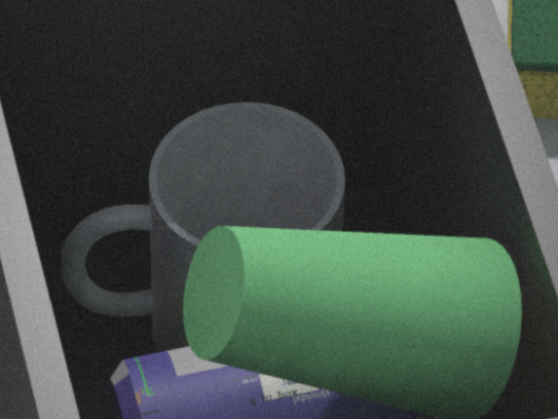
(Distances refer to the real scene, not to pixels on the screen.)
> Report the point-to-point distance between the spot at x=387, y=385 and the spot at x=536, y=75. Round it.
0.3 m
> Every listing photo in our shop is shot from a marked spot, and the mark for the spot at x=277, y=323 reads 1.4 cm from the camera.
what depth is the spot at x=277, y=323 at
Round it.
That 1.4 cm doesn't fit this picture. I'd estimate 1.4 m.
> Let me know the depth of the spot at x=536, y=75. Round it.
1.7 m
